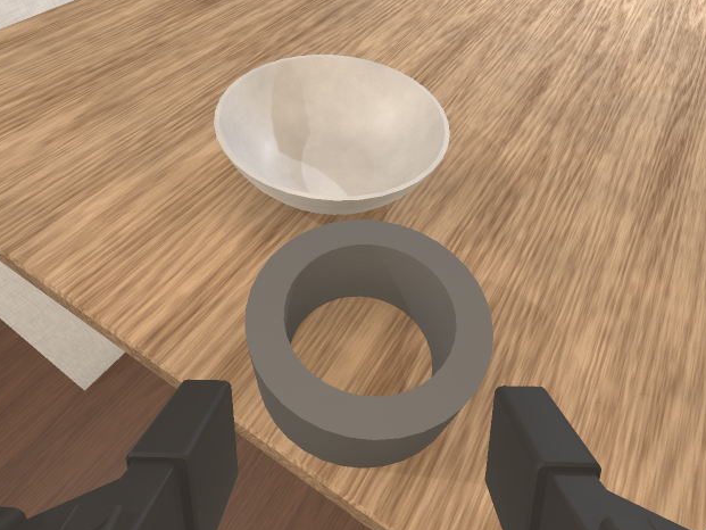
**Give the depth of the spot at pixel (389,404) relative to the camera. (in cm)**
16.9 cm

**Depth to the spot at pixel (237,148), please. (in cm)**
27.9 cm

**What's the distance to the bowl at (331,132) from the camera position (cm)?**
33.3 cm

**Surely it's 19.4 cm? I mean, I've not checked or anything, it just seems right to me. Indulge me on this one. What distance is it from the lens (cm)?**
33.3 cm

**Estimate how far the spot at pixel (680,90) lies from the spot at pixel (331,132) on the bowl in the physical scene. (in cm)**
34.7 cm

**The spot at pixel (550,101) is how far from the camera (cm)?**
39 cm

